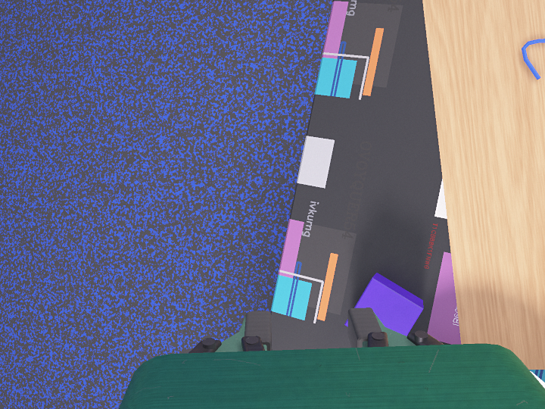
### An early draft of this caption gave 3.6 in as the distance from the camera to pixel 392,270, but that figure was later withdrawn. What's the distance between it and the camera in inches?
18.9 in

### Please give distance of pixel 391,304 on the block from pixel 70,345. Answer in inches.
53.6 in

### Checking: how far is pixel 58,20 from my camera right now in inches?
61.8 in

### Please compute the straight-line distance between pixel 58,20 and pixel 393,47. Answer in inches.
57.3 in

